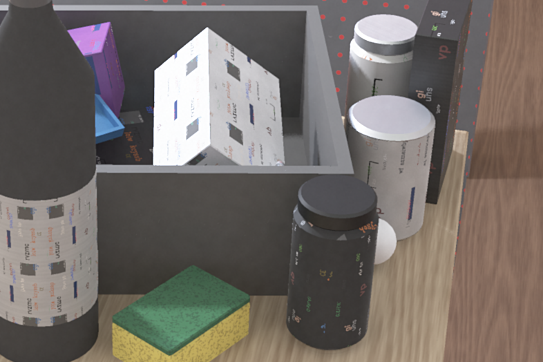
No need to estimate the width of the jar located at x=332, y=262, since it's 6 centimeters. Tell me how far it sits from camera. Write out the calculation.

Physical size = 6.0 cm, as given
Edges: (290, 257), (374, 266)
Size in pixels = sqrt((374 - 290)^2 + (266 - 257)^2) = 84 px
Focal length: about 1490 px
Distance from the camera = focal length * physical size / size in pixels = 1490 * 6.0 / 84 = 106.4 cm
